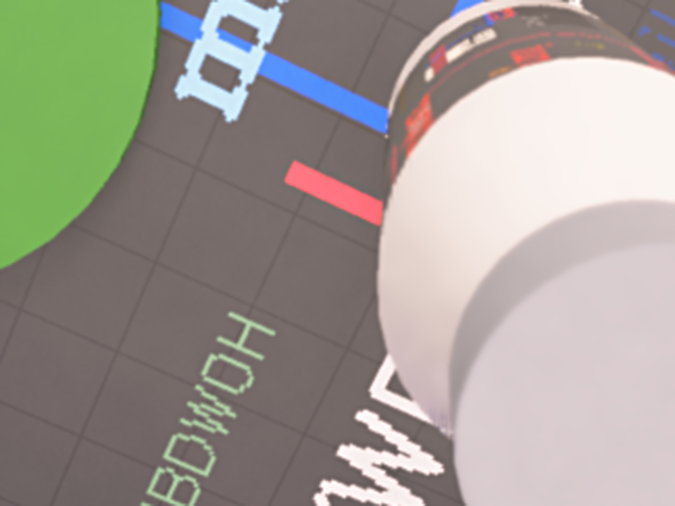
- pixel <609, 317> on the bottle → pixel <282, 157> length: 4.9 in
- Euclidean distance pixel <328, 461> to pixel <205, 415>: 0.9 in
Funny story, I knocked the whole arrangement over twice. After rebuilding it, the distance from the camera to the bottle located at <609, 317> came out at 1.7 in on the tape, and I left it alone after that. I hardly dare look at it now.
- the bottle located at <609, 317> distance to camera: 1.7 in
